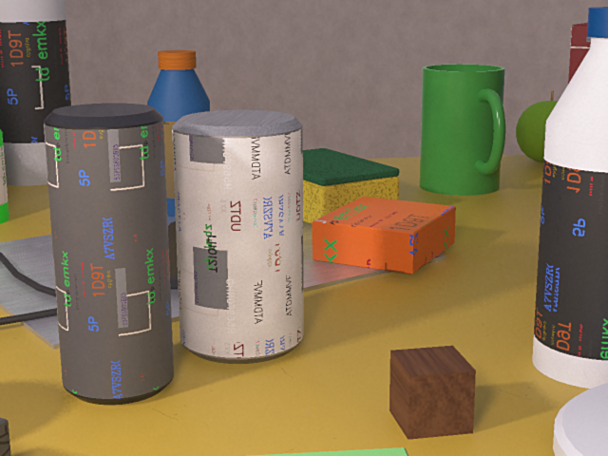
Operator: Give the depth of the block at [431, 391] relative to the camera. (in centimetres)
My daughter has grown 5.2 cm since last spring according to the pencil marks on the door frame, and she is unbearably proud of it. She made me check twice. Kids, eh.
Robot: 41.9
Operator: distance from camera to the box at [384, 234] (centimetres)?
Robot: 64.3
